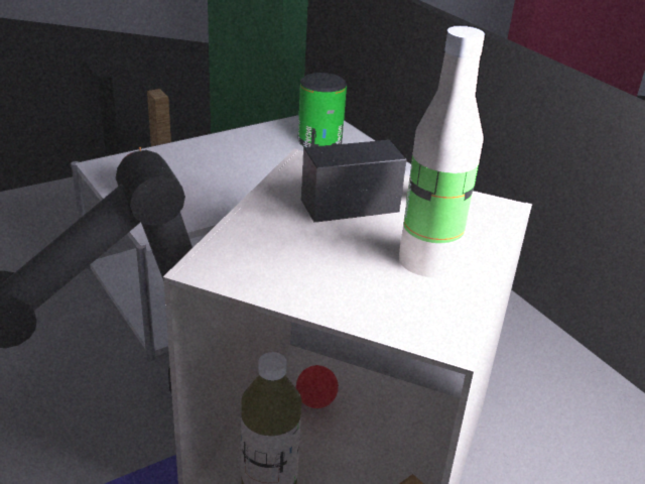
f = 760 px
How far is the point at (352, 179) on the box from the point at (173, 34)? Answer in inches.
Straight line: 145 inches.
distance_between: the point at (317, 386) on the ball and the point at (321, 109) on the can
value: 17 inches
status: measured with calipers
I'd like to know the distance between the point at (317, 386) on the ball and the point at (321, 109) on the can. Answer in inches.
Straight line: 17 inches.
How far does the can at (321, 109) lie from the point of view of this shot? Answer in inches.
Depth: 45 inches.
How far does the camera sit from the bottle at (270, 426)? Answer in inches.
The camera is 31 inches from the bottle at (270, 426).
